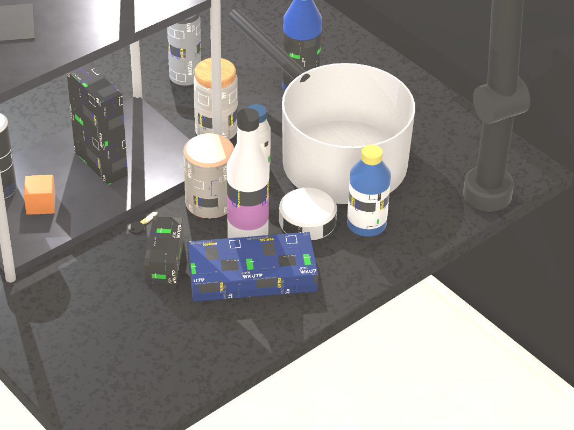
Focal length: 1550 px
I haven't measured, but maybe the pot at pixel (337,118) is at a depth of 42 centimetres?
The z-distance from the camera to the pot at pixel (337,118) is 246 centimetres.
